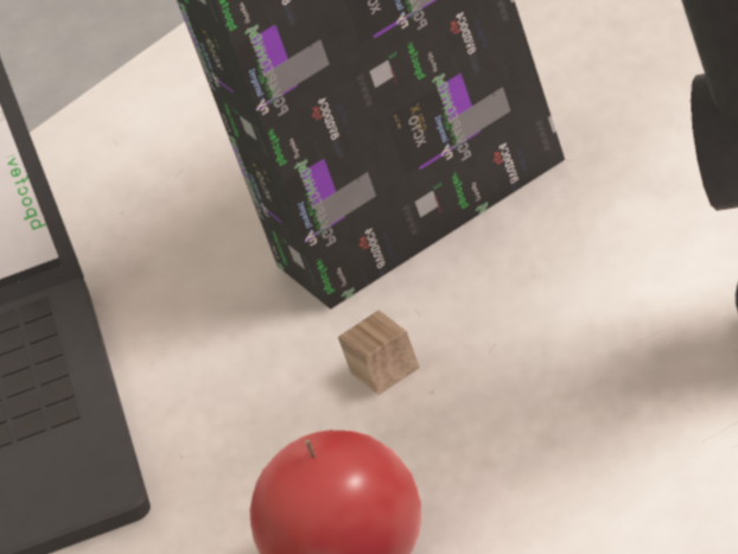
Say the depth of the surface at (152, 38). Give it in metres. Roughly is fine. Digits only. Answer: 4.1
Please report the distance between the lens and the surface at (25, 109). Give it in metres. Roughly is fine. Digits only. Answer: 4.1
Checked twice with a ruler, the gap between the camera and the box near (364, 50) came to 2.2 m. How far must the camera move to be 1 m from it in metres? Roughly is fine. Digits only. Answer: 1.2
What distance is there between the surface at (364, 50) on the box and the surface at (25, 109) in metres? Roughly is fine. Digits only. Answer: 2
